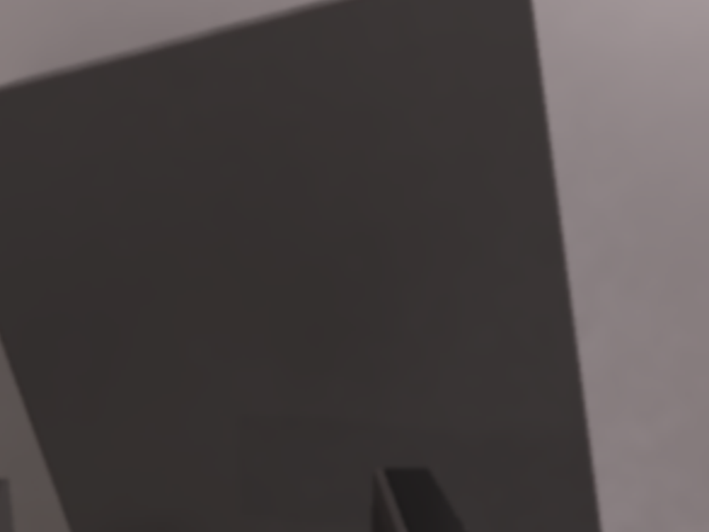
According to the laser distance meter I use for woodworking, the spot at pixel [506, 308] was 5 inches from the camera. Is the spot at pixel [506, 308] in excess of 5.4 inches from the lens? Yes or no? No.
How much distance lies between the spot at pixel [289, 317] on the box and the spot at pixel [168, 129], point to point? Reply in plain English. It comes to 1.2 inches.
